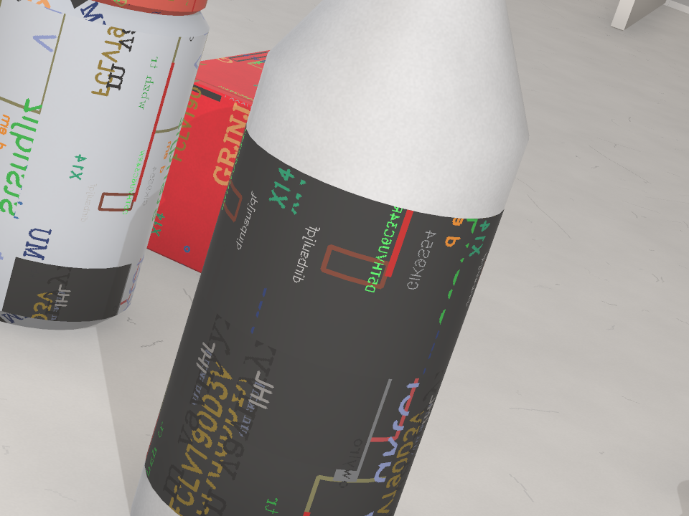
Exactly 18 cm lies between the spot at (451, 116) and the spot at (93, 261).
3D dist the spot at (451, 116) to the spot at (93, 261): 18 cm
